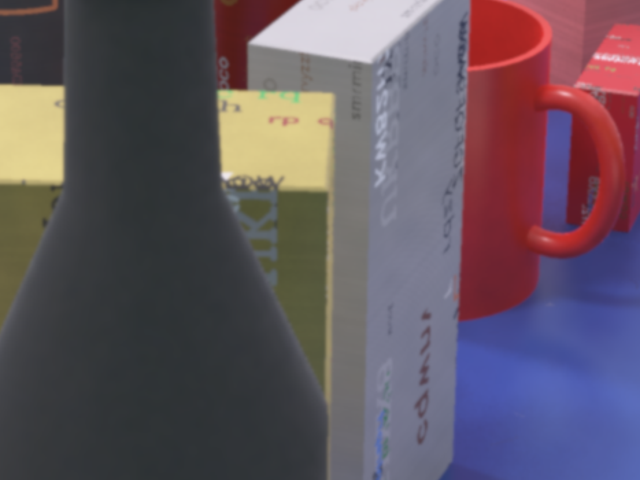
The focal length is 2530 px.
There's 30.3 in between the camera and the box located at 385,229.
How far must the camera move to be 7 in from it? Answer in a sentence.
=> That would be 23.3 in.
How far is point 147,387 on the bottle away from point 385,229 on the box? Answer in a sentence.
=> Measured point to point, point 147,387 on the bottle and point 385,229 on the box are 11.1 in apart.
